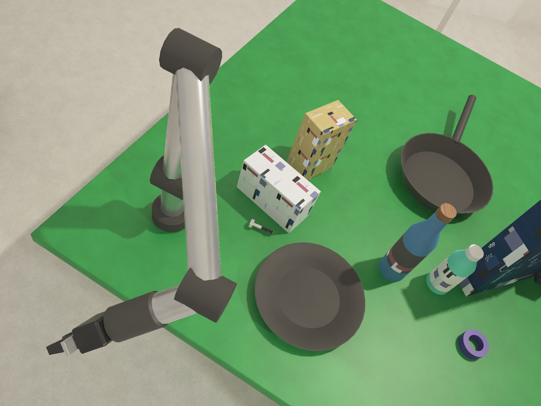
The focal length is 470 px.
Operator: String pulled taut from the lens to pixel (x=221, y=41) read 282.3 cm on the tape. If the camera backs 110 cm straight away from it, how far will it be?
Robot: That would be 392.3 cm.
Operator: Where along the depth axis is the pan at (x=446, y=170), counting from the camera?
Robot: Depth: 134.3 cm.
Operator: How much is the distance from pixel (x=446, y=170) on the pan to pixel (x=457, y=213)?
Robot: Straight line: 17.1 cm.
